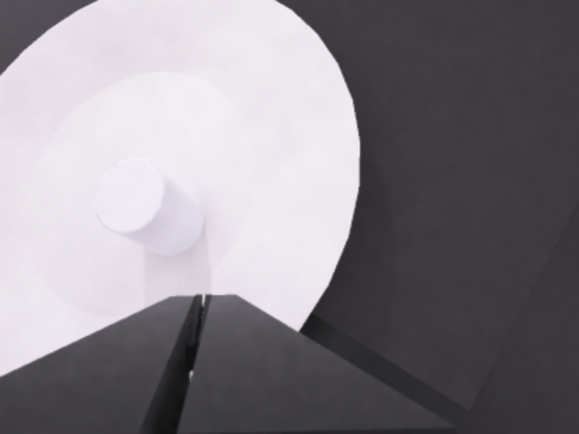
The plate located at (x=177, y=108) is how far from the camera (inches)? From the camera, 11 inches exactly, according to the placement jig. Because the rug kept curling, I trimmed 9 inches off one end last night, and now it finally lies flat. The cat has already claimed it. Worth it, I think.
11

